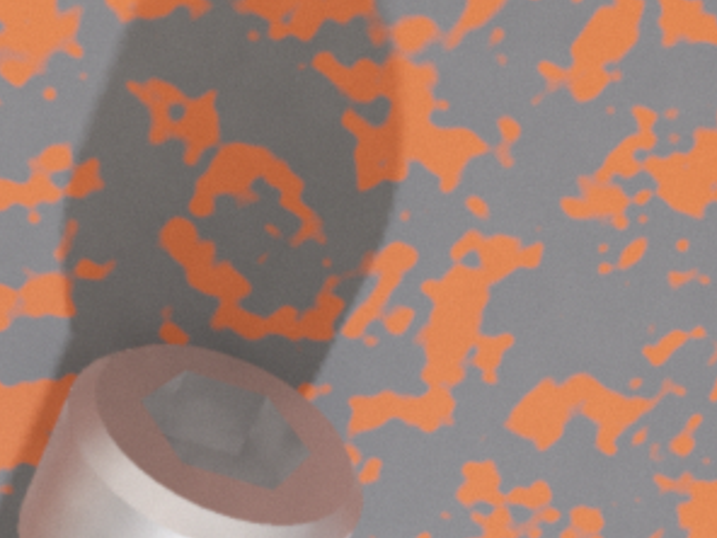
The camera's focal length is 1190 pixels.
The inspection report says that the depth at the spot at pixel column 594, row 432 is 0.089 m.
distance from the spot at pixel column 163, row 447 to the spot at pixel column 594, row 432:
0.035 m.
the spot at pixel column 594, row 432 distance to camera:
0.089 m.
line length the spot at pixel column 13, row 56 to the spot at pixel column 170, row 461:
0.026 m.
